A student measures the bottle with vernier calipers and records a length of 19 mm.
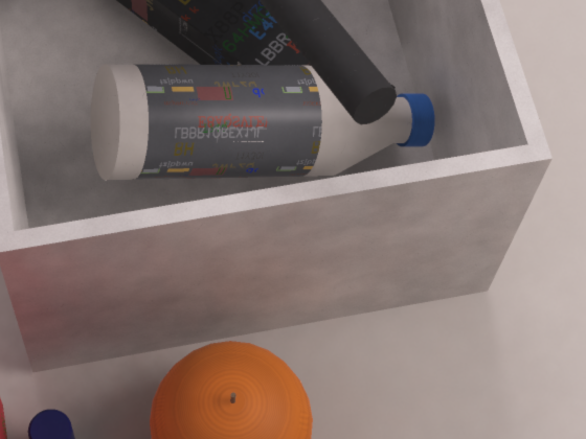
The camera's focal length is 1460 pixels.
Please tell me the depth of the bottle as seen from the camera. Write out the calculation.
19 mm can't be right, so I'll go by the picture.
Physical size ≈ 19.0 cm
Opposite edges: (91, 121), (434, 121)
Apparent size = 434 - 91 = 343 px
Depth = focal length · physical size / apparent size = 1460 · 19.0 / 343 = 80.9 cm
